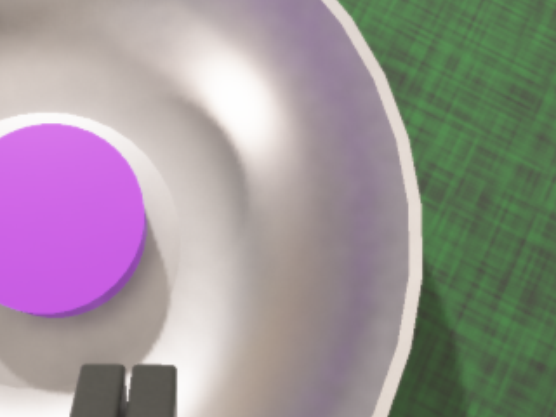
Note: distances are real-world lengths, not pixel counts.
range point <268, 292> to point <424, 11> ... 10.1 cm
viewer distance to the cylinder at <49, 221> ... 21.6 cm
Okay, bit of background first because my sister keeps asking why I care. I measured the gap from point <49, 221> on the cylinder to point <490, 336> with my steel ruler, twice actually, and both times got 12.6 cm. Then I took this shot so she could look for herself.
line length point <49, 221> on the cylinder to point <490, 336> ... 12.6 cm
